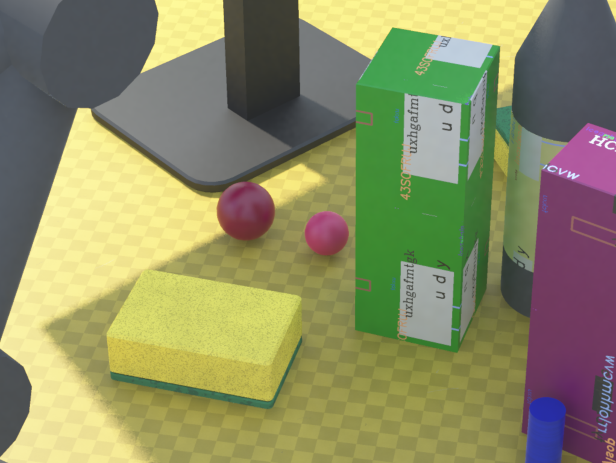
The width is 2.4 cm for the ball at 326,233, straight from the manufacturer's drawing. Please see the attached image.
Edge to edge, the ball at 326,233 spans 2.4 cm.
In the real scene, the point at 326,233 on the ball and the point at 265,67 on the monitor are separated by 14.7 cm, point to point.
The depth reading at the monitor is 111.8 cm.
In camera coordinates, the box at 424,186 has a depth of 90.8 cm.
